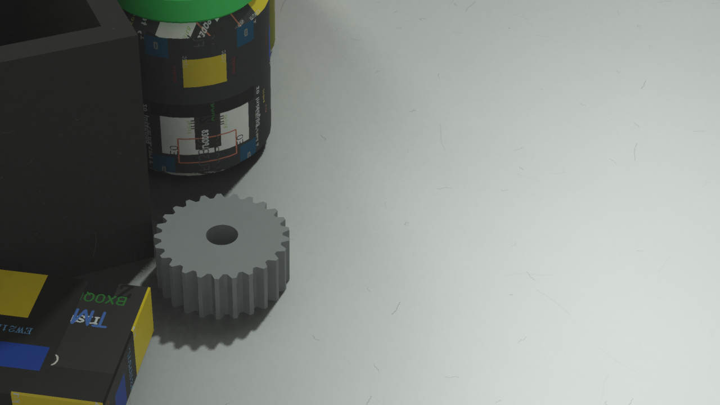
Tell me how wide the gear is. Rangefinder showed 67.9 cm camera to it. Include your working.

Depth = 67.9 cm (given)
Endpoints: (155, 256), (289, 256)
Span in the image = 289 − 155 = 134 px
Focal length ≈ 1540 px
Real span = depth × span in the image ÷ focal length = 67.9 × 134 ÷ 1540 = 5.9 cm
